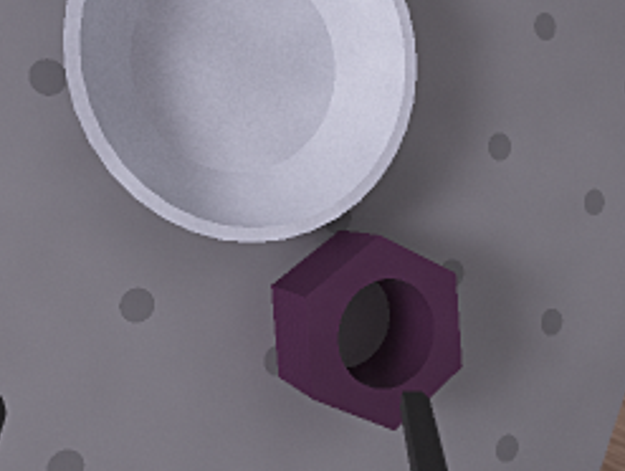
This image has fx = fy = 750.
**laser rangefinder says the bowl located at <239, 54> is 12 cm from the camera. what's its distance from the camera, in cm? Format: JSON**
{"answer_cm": 12}

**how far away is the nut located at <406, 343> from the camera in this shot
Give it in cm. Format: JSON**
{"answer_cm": 13.2}

